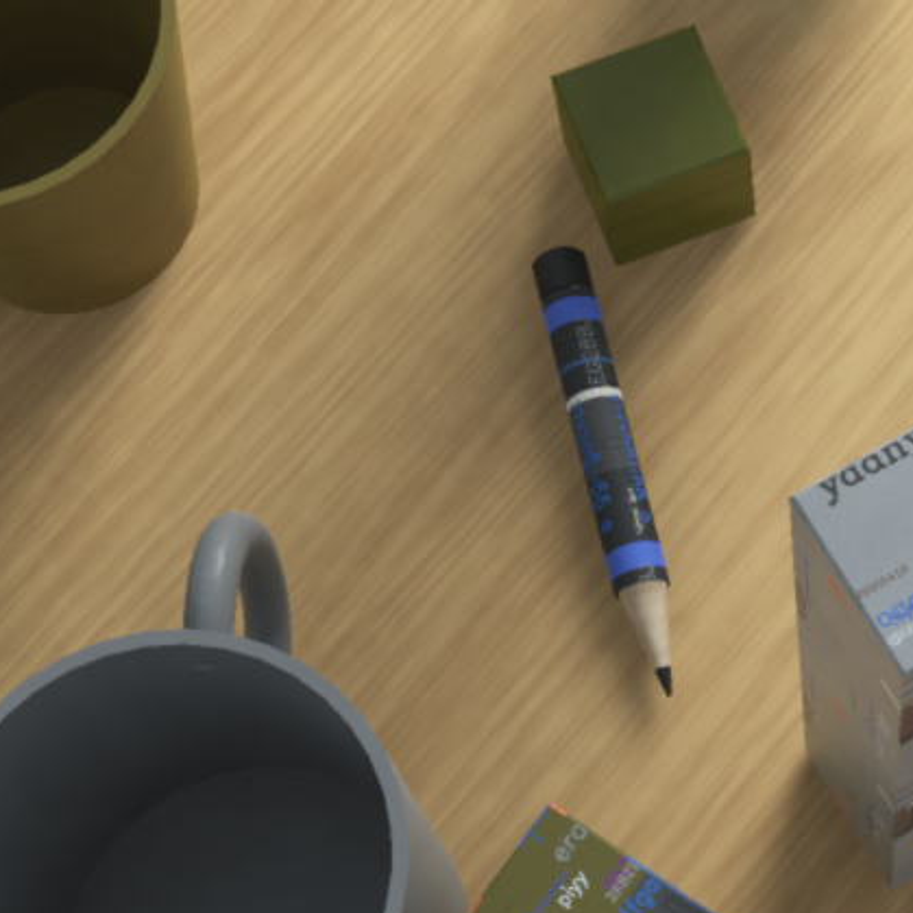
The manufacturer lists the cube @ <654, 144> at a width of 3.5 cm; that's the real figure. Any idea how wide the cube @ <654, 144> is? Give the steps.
True size = 3.5 cm (given)
Answer: 3.5 cm
